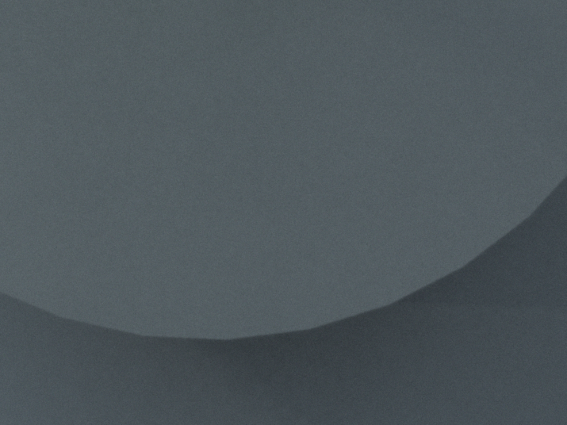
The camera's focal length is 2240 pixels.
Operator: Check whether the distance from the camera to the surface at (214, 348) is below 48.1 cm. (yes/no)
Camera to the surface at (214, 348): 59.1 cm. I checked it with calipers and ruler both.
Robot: no
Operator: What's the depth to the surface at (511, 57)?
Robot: 43.4 cm
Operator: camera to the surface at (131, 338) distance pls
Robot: 59.1 cm
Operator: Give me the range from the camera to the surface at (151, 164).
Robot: 43.1 cm
